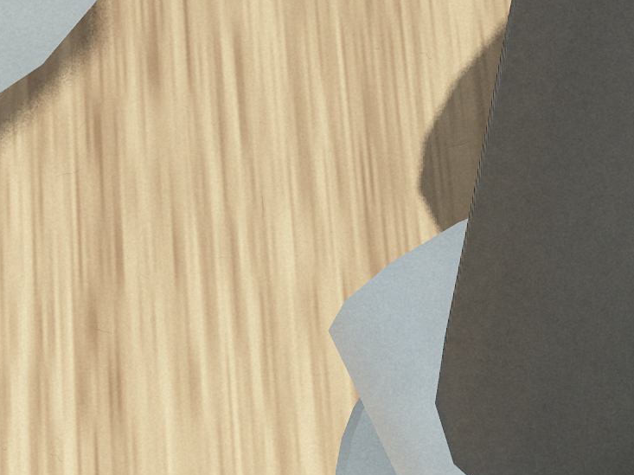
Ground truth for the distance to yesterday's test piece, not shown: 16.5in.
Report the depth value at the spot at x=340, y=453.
It's about 28.3in away.
